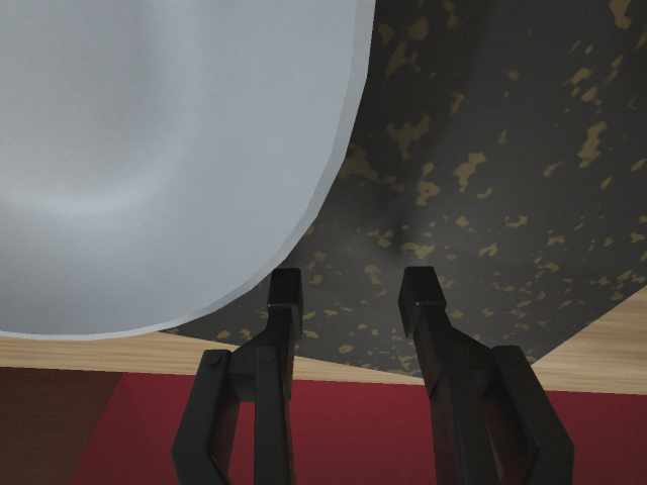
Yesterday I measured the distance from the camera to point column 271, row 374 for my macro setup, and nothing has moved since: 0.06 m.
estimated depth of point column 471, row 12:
0.057 m
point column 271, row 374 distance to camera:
0.06 m
